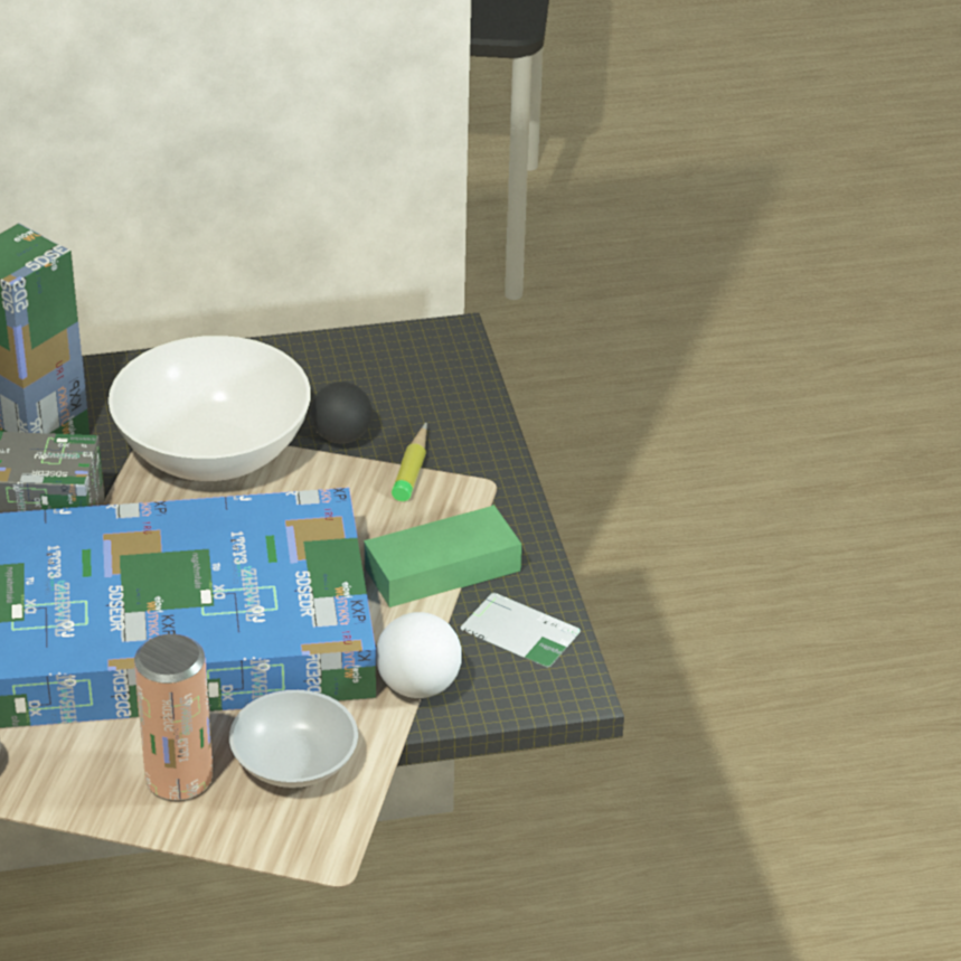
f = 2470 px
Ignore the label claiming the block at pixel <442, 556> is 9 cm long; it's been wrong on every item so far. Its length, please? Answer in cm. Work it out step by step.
Depth ≈ 209.6 cm
Endpoints: (370, 575), (515, 535)
Apparent span = √((515 - 370)² + (575 - 535)²) = 150 px
Real span = depth × apparent span / focal length = 209.6 × 150 / 2470 = 12.7 cm
